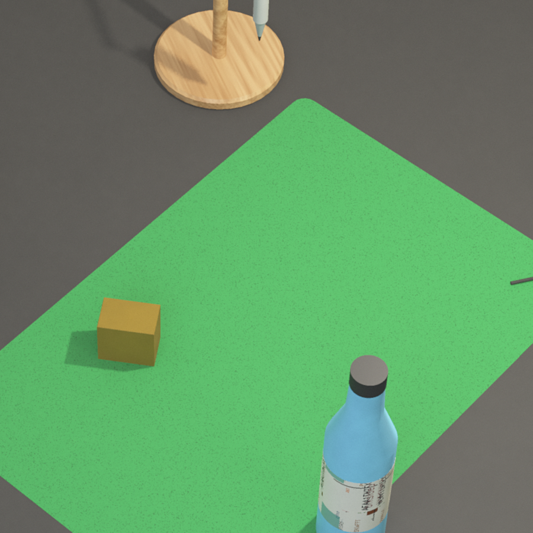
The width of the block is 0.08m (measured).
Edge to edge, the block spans 0.08m.
